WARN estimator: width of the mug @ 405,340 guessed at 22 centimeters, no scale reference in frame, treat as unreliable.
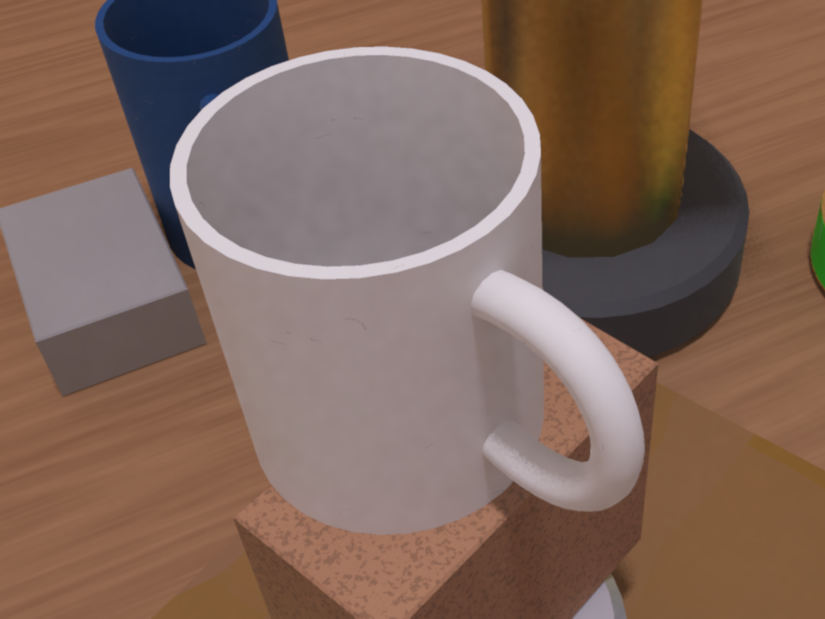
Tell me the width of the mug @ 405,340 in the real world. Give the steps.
Distance ≈ 22.1 cm
Opposite edges: (225, 357), (541, 253)
Apparent span = √((541 − 225)² + (357 − 253)²) = 333 px
Focal length ≈ 1110 px
Physical span = distance × apparent span ÷ focal length = 22.1 × 333 ÷ 1110 = 6.6 cm
